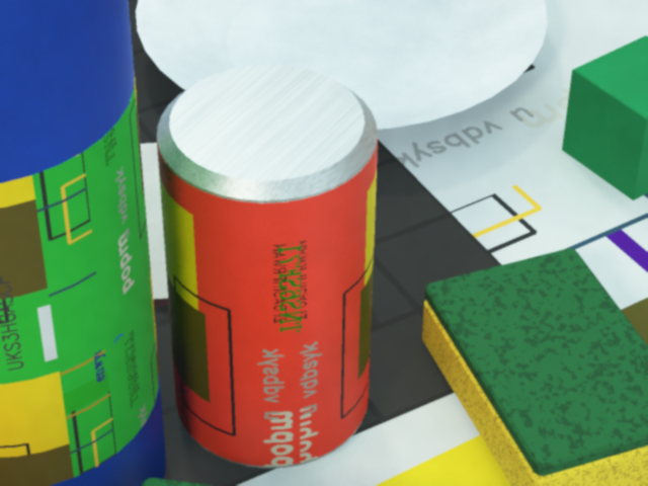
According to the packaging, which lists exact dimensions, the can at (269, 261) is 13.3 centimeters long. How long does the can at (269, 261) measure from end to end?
13.3 centimeters end to end.
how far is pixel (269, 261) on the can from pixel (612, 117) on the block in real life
Straight line: 21.5 centimeters.
